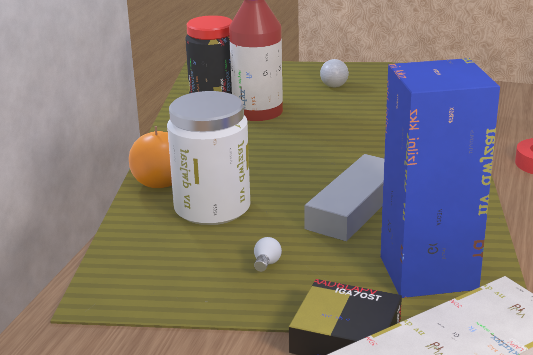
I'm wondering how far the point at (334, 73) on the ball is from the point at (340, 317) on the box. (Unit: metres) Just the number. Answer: 0.553
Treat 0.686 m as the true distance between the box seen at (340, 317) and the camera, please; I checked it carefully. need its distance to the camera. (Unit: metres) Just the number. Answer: 0.686
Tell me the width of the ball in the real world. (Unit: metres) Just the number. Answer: 0.039
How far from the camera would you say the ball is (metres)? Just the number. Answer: 1.183
